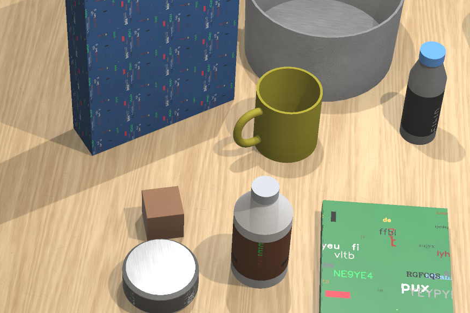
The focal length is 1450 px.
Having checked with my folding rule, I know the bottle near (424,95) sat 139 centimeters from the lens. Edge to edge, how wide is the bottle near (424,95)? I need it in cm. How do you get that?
Distance from the camera ~ 139.0 cm (from the question)
Edge pixels: (406, 89), (443, 96)
Apparent size = sqrt((443 - 406)**2 + (96 - 89)**2) = 38 px
Actual size = distance from the camera * apparent size / focal length = 139.0 * 38 / 1450 = 3.6 cm
